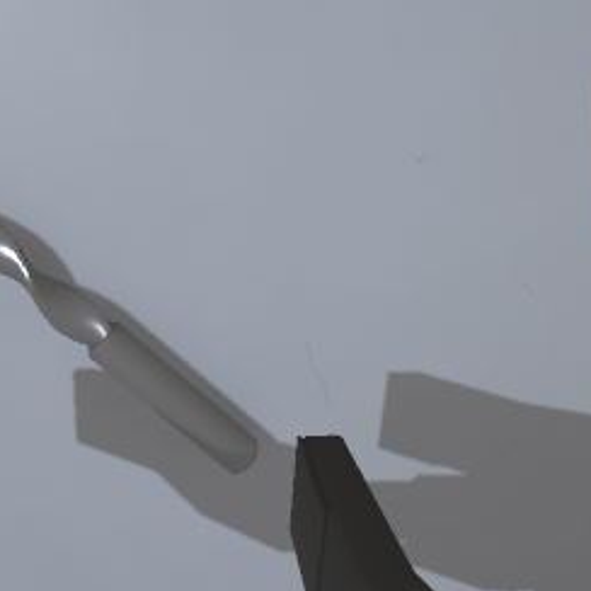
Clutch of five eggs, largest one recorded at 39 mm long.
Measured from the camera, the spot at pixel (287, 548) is 174 mm away.
